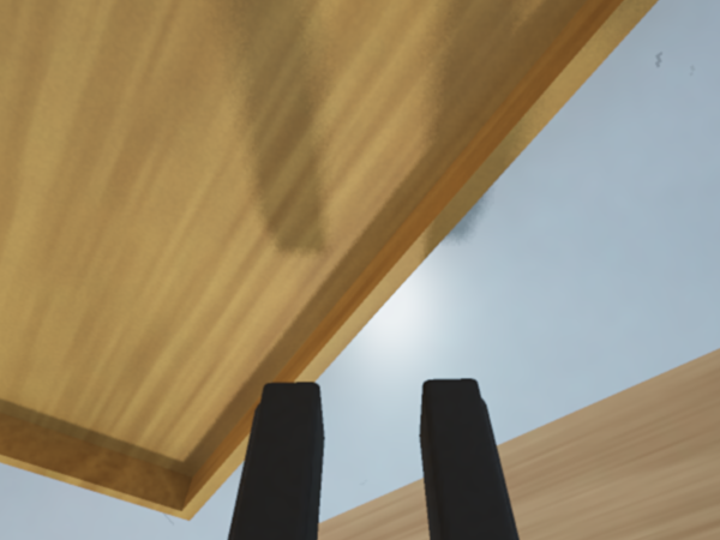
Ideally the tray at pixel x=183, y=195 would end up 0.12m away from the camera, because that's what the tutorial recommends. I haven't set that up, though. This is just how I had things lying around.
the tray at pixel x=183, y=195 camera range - 0.098m
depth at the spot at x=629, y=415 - 0.135m
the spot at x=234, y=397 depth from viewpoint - 0.132m
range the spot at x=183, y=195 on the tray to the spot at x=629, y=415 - 0.118m
